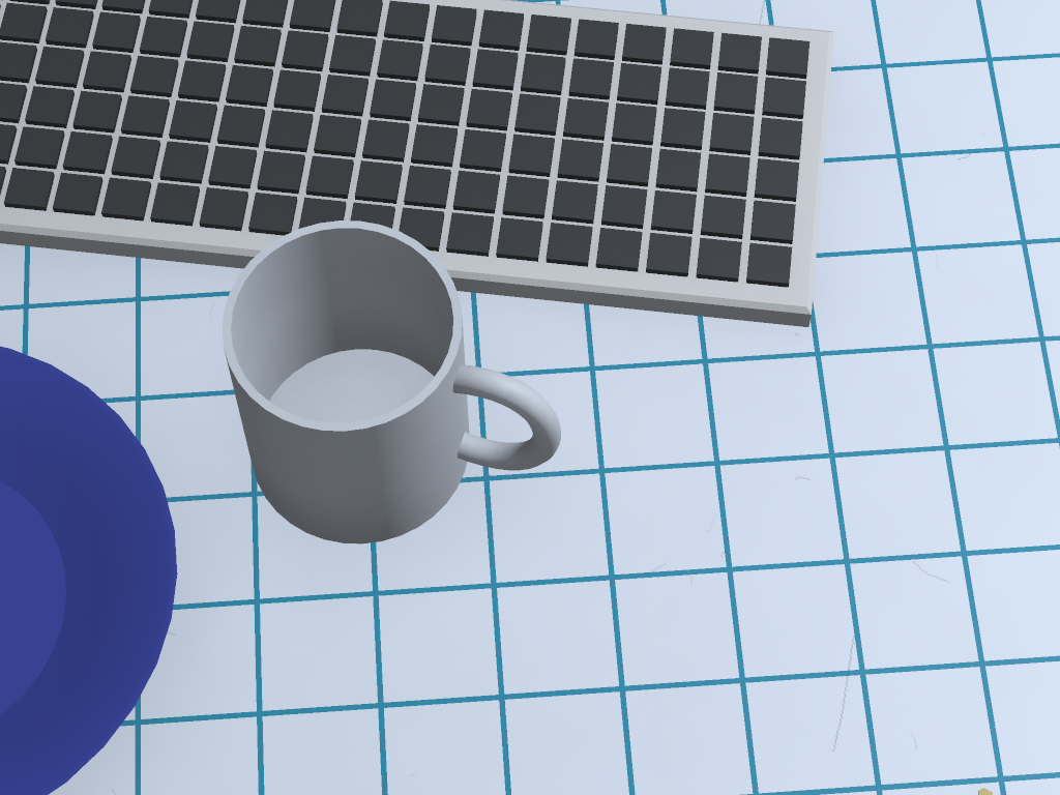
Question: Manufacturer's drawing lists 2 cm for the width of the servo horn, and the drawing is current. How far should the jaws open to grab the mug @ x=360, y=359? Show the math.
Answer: Depth ~ 85.2 cm
Edges: (246, 435), (462, 324)
Size in pixels = sqrt((462 - 246)**2 + (435 - 324)**2) = 243 px
Focal length ~ 2490 px
True size = depth * size in pixels / focal length = 85.2 * 243 / 2490 = 8.3 cm
